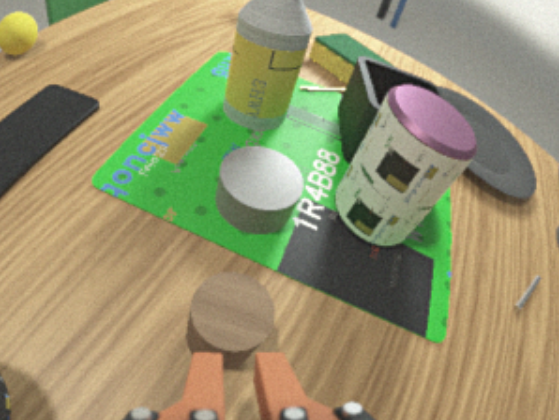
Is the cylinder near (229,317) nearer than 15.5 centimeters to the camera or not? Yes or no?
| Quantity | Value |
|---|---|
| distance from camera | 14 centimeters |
yes
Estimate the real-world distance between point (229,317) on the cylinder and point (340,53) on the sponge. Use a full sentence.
The direct distance between point (229,317) on the cylinder and point (340,53) on the sponge works out to 30.1 centimeters.
